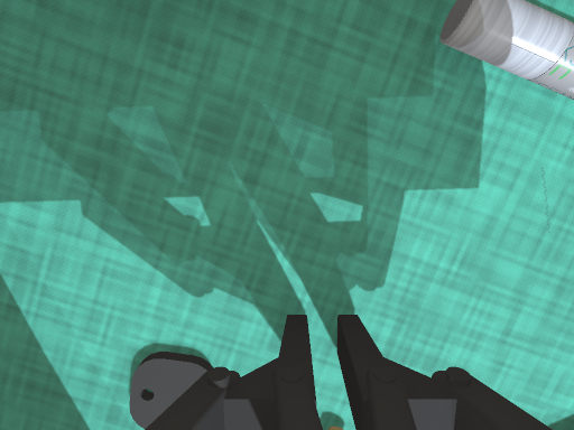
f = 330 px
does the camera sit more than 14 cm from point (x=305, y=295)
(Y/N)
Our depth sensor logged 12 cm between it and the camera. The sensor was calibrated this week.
N
